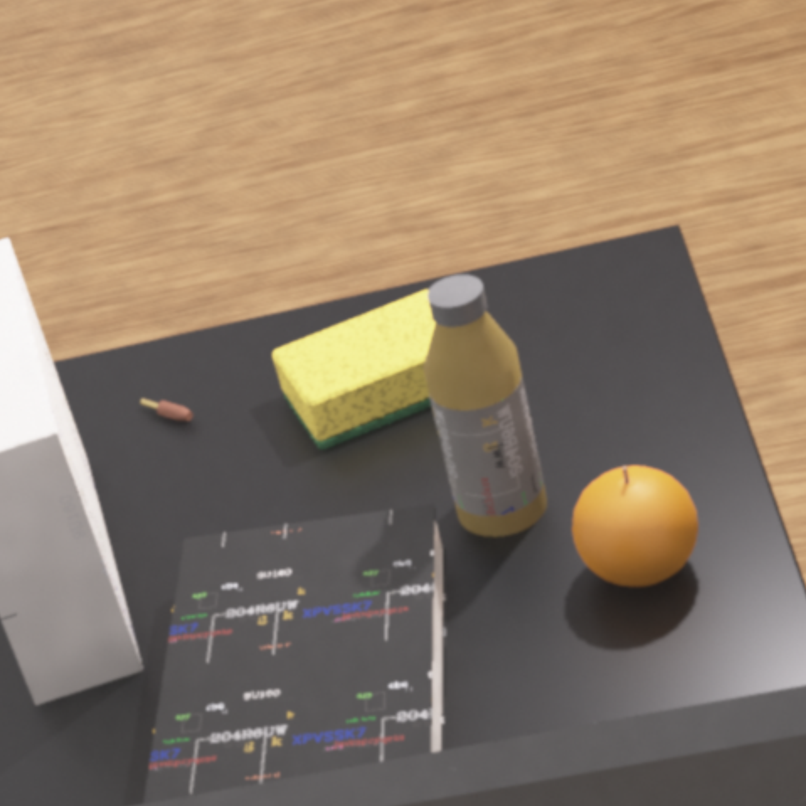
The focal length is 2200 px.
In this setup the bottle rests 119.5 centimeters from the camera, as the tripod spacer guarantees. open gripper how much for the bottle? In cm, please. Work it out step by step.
Distance ≈ 119.5 cm (given)
Endpoints: (435, 415), (524, 395)
Size in pixels = √((524 - 435)² + (415 - 395)²) = 91 px
Actual size = distance × size in pixels / focal length = 119.5 × 91 / 2200 = 4.9 cm
